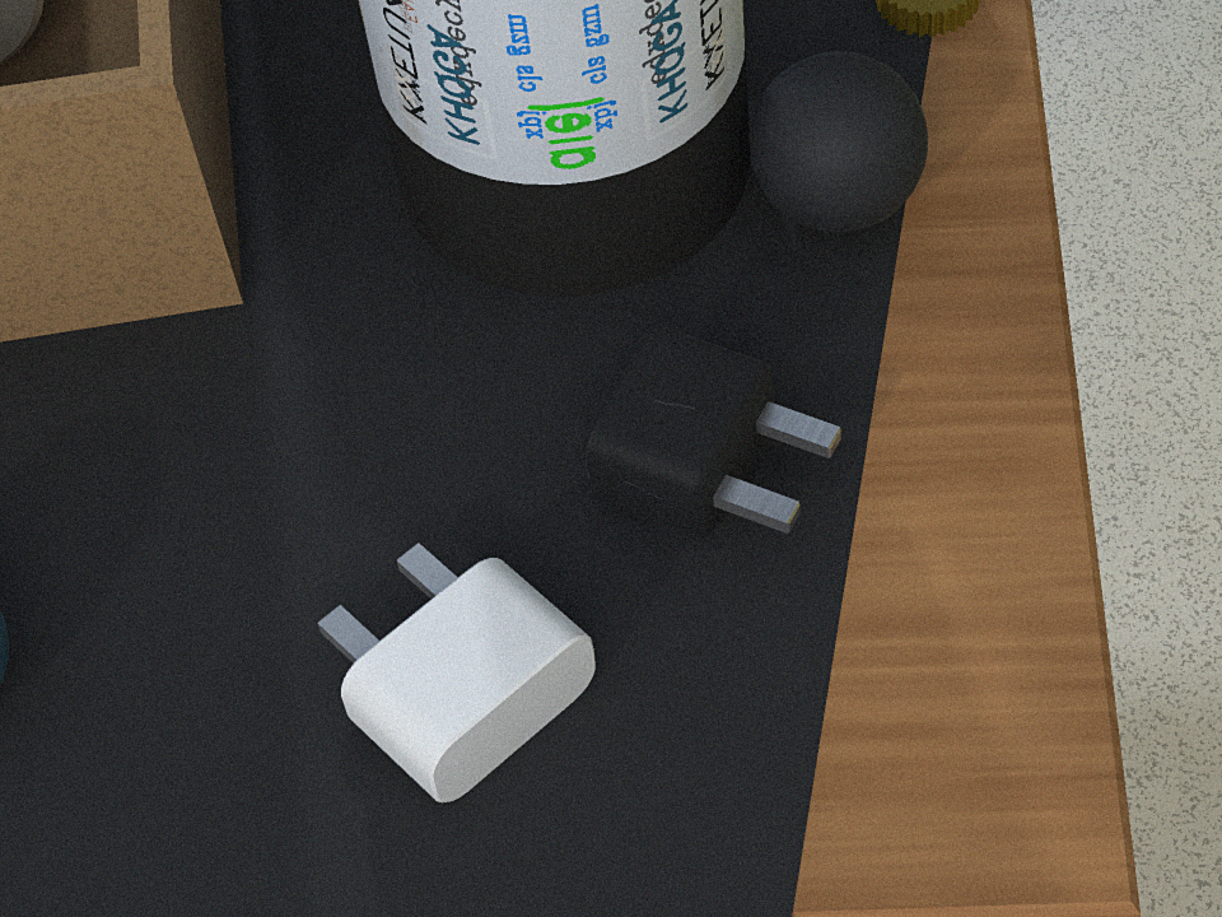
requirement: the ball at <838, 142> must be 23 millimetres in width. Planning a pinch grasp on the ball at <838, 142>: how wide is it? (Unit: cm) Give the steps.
Distance: about 57.6 cm
Endpoints: (775, 205), (902, 78)
Size in pixels = sqrt((902 - 775)^2 + (205 - 78)^2) = 180 px
Focal length: about 2450 px
Physical size = distance * size in pixels / focal length = 57.6 * 180 / 2450 = 4.2 cm
